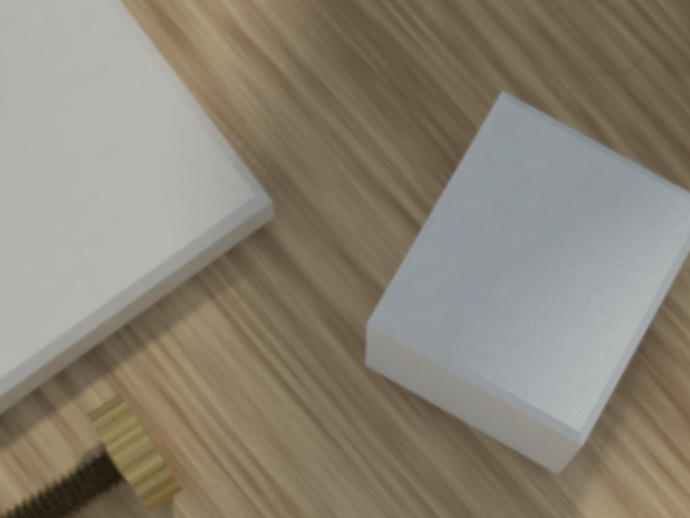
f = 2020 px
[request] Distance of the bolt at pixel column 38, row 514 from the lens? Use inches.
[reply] About 13.1 inches
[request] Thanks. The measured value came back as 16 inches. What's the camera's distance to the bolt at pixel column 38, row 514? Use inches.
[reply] 16 inches
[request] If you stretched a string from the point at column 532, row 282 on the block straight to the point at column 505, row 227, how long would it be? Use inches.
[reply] About 0.5 inches
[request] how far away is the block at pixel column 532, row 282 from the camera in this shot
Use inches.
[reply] About 14.9 inches
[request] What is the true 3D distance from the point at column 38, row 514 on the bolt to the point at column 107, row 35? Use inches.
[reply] About 3.9 inches
